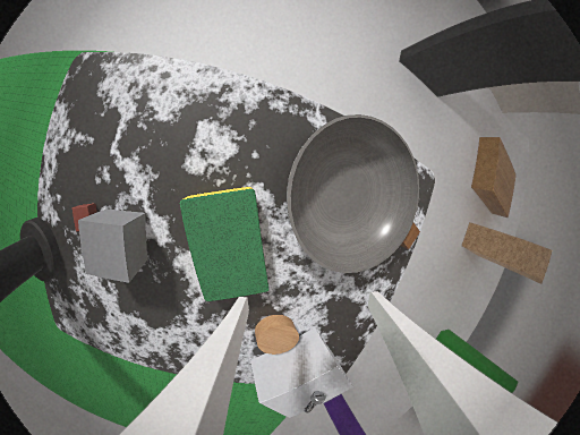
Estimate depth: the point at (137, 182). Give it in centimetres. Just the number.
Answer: 17.9
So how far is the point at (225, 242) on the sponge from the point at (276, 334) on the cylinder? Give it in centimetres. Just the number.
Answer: 14.1
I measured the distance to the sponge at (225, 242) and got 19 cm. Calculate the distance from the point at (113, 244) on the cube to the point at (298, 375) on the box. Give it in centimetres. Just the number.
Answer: 25.5
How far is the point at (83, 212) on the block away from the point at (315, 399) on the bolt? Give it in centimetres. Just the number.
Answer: 35.3
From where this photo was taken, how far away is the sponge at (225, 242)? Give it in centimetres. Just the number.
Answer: 19
